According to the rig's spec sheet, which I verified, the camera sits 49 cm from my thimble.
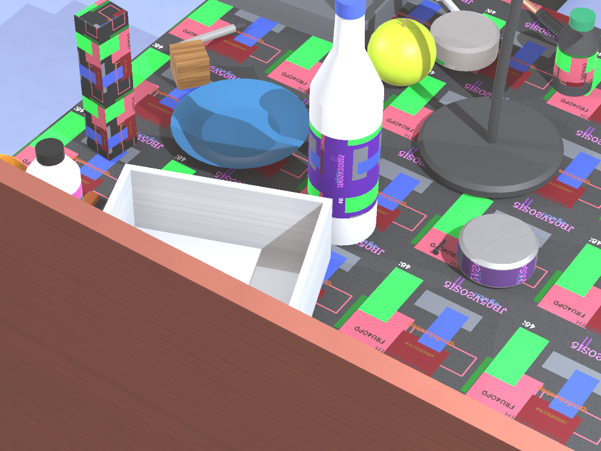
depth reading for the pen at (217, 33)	202 cm
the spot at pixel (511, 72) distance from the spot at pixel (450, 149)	19 cm
